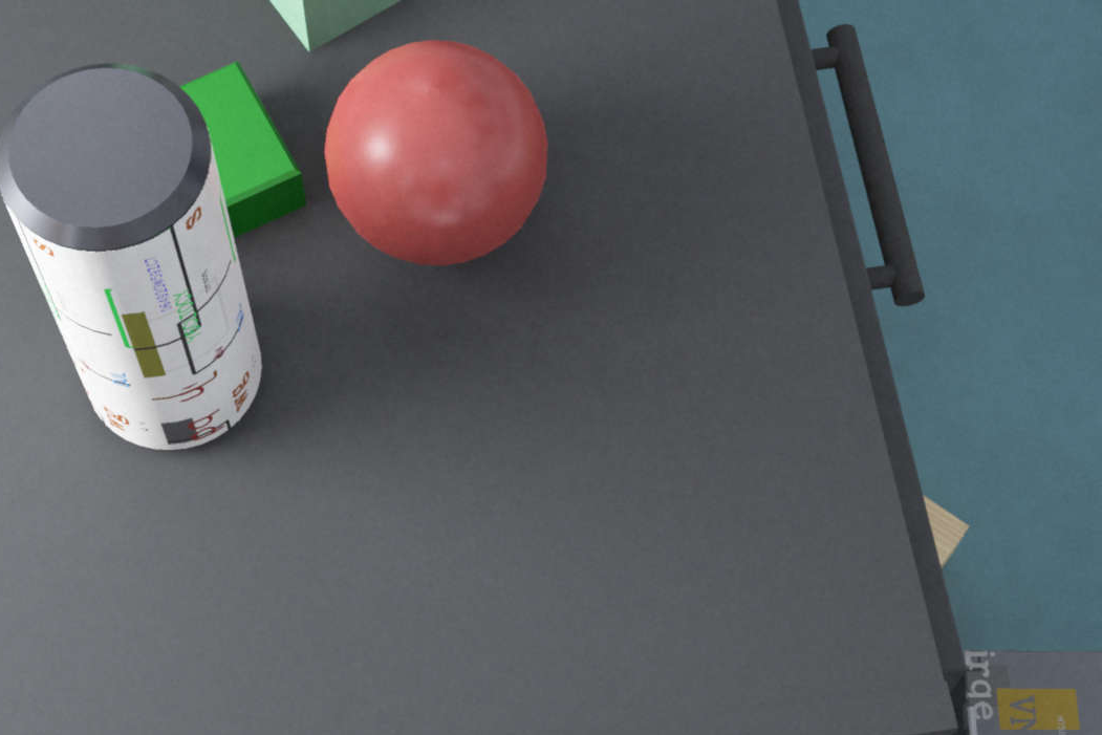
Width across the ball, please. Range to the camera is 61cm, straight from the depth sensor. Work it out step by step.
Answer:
Depth ~ 61.0 cm (as stated)
Edges: (325, 152), (546, 152)
Apparent size = 546 - 325 = 221 px
Focal length ~ 2070 px
True size = depth * apparent size / focal length = 61.0 * 221 / 2070 = 6.5 cm
